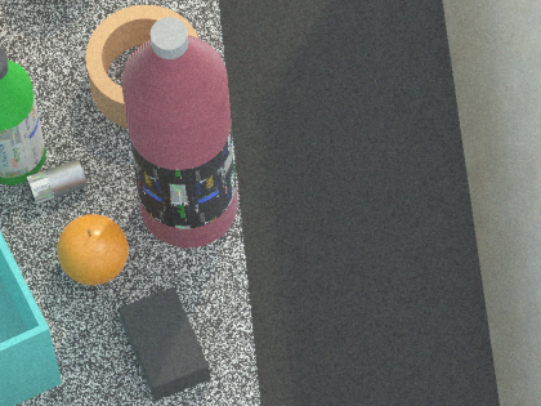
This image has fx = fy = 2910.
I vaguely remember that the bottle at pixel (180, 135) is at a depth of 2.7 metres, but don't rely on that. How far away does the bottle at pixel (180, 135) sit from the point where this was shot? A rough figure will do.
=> 2.4 metres from the camera.
